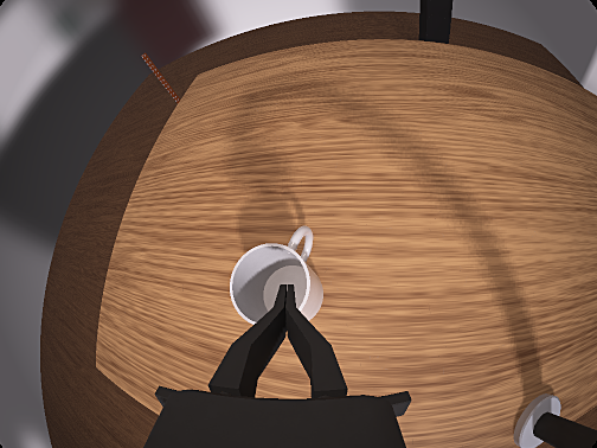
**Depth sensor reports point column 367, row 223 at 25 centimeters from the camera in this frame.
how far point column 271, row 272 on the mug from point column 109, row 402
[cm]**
198

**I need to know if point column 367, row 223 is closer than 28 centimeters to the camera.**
yep

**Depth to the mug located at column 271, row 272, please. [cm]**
25

